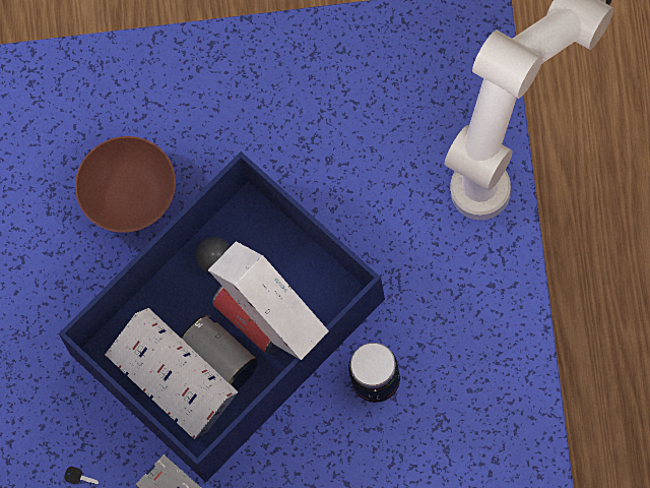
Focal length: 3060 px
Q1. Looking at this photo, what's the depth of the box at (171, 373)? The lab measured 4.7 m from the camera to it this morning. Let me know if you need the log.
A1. 4.7 m.

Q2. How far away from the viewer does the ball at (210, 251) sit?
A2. 4.79 m.

